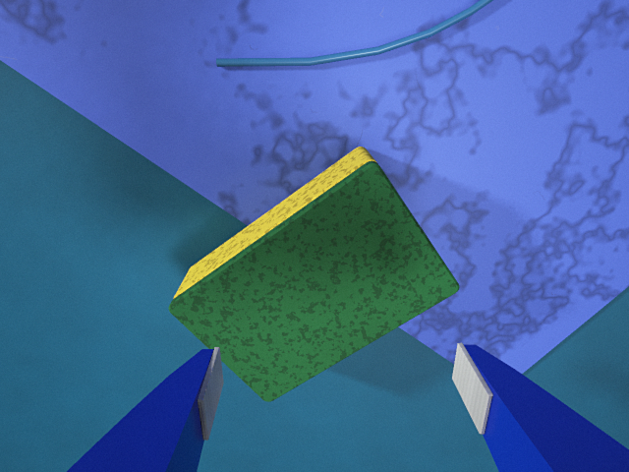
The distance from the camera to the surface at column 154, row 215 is 20.1 centimeters.
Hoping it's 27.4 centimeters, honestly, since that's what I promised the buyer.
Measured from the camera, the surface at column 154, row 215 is 20.1 centimeters away.
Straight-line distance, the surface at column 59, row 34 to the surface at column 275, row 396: 19 centimeters.
